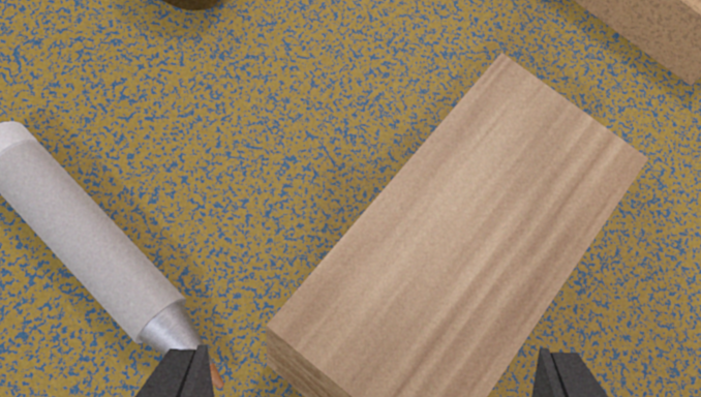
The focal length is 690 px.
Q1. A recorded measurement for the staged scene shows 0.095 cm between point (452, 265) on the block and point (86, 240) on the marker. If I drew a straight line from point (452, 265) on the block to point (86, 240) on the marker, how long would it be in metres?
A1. Roughly 0.095 m. The 0.095 cm figure must have the wrong number or unit.

